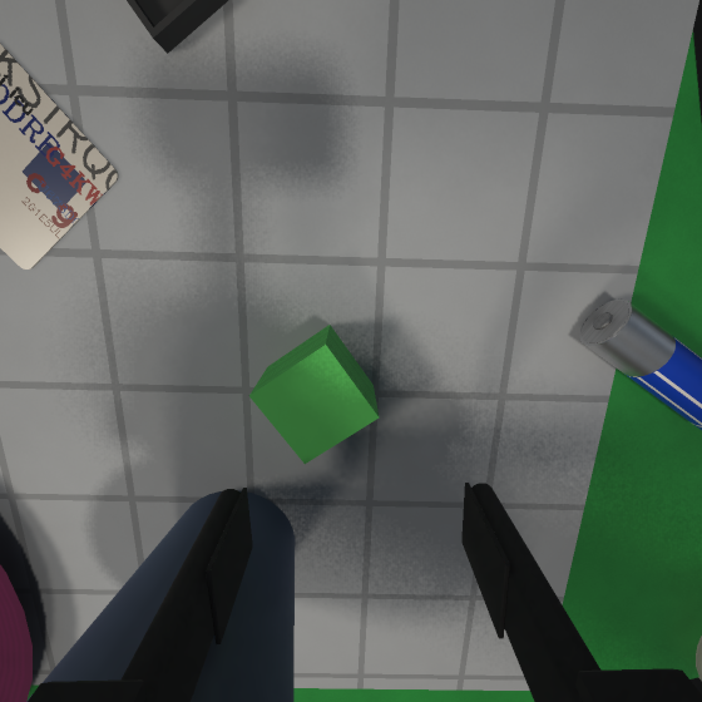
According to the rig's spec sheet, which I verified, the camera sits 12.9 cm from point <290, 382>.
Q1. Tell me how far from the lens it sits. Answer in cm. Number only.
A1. 12.9

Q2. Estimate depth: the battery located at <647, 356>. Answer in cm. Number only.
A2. 13.9

